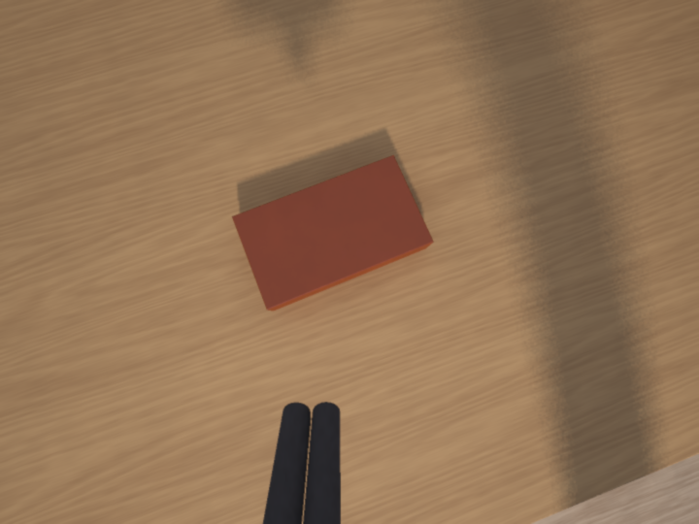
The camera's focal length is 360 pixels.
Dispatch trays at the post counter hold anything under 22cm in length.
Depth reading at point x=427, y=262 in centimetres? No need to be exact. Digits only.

35

